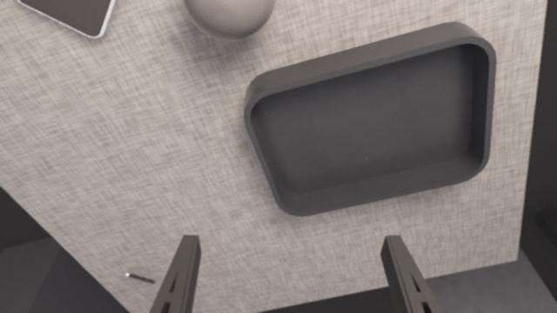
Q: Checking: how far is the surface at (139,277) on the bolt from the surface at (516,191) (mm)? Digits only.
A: 481
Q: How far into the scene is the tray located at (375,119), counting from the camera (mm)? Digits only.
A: 380
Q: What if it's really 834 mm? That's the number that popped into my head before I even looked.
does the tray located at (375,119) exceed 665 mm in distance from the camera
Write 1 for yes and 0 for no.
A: 0
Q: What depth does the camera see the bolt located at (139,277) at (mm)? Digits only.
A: 519
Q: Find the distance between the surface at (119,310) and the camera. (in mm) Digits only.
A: 1627
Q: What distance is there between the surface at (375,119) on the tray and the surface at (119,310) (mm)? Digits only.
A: 1611
